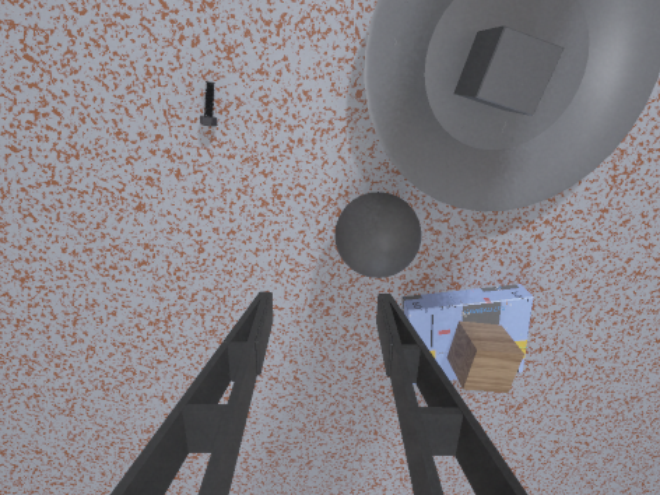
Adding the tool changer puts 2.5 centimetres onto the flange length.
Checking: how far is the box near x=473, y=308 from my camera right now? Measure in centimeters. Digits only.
30.4
